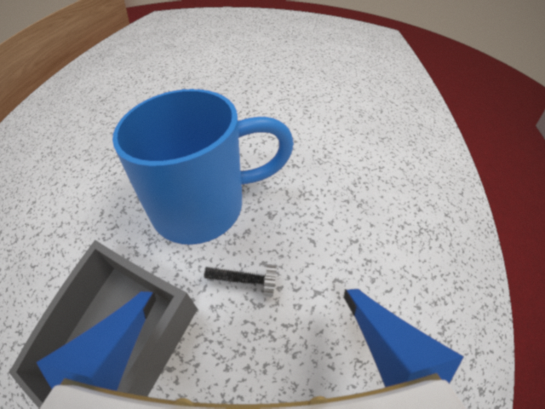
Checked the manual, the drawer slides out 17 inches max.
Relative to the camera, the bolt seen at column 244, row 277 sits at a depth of 6 inches.
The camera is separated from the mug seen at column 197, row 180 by 5 inches.
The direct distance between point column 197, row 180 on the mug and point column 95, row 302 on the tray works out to 4 inches.
